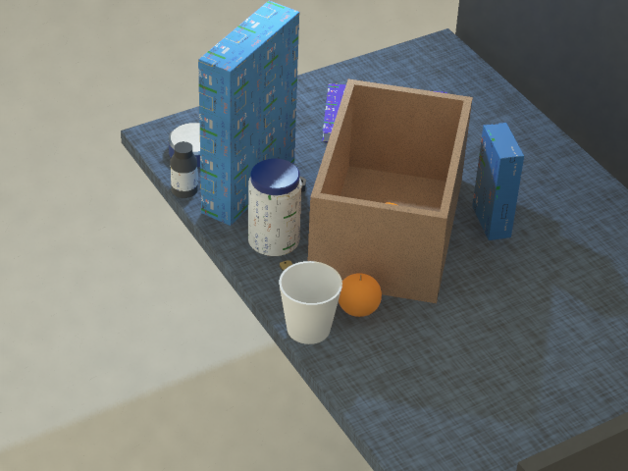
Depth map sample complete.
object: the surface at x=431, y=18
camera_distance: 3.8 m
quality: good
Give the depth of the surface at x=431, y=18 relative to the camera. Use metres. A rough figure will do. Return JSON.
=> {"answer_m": 3.8}
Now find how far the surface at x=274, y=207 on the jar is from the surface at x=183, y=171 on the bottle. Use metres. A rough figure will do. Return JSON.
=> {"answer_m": 0.2}
